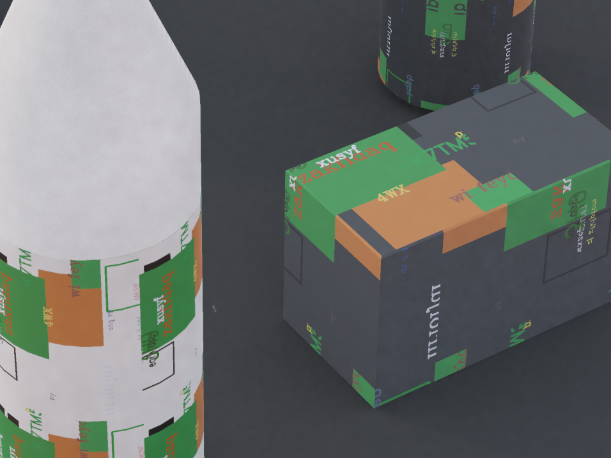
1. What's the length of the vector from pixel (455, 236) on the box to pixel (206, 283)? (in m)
Somewhere around 0.132 metres.
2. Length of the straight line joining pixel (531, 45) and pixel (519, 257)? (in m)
Just about 0.179 metres.
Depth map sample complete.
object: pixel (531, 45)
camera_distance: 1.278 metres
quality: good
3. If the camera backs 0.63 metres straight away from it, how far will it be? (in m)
Going by the figure you gave, it's 1.908 metres.
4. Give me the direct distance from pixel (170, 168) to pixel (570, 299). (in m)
I get 0.286 metres.
